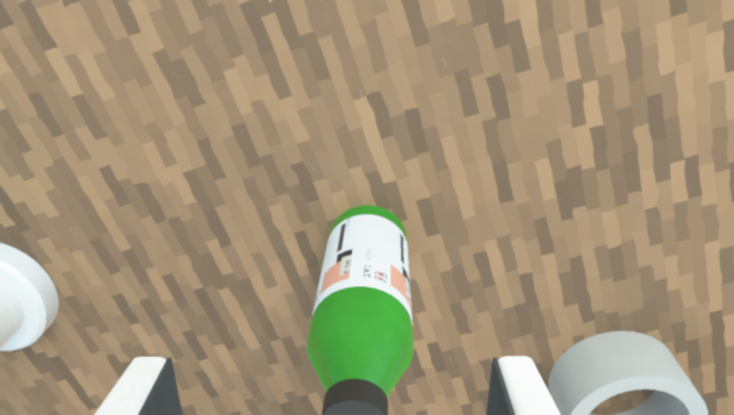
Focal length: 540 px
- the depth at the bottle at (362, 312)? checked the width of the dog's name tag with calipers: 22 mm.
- The depth is 269 mm.
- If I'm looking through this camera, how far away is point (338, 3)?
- I'd estimate 319 mm.
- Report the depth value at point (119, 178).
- Looks like 374 mm.
